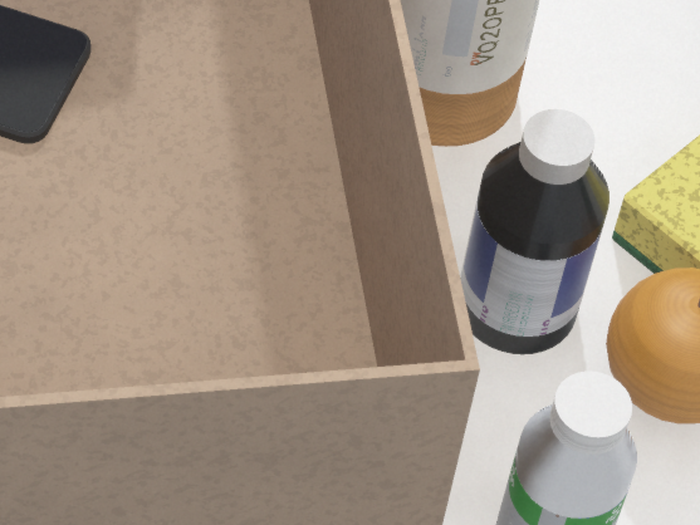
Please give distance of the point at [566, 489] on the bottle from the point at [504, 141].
The straight-line distance between the point at [566, 489] on the bottle and the point at [504, 141] is 25.6cm.
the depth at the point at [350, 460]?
Seen from the camera, the point at [350, 460] lies at a depth of 91.3cm.
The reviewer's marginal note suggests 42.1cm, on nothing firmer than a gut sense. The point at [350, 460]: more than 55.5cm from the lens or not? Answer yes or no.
Yes.
